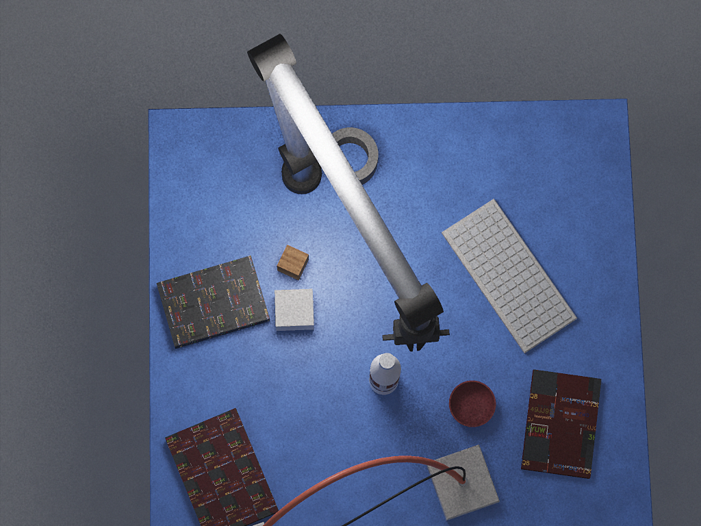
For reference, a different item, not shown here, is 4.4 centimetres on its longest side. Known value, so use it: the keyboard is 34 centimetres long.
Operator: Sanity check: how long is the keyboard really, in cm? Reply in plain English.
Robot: It's 34 centimeters long.
